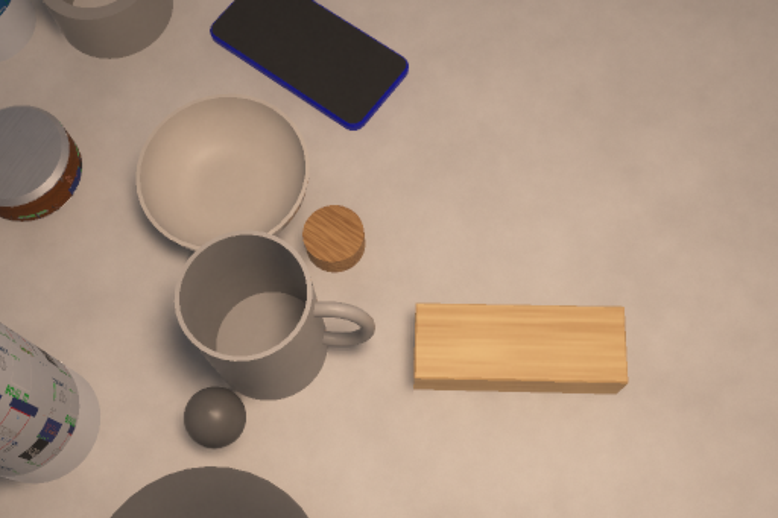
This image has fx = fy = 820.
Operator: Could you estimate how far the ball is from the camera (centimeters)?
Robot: 54.3 cm
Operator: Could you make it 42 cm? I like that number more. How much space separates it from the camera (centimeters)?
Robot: 54.3 cm
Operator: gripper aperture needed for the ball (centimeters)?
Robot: 4 cm
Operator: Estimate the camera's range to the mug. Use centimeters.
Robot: 60.1 cm
